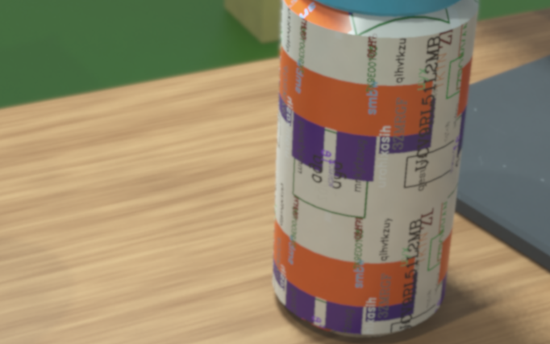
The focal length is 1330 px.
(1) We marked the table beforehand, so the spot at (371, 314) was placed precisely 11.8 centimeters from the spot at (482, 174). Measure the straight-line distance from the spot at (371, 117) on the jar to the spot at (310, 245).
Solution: 5.8 centimeters
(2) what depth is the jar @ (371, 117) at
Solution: 42.4 centimeters
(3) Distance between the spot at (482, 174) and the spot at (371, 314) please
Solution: 11.8 centimeters
